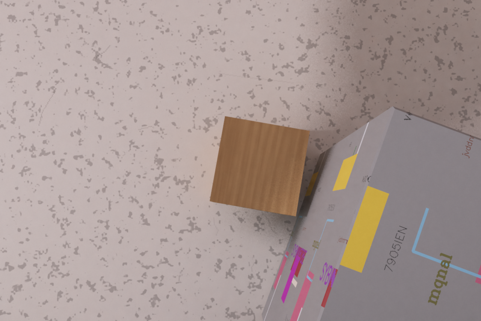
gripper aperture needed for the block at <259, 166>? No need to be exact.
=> My estimate is 2 in.
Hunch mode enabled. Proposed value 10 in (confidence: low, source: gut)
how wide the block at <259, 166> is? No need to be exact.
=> Around 2 in, I'd say.
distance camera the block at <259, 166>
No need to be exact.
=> 11 in or so.
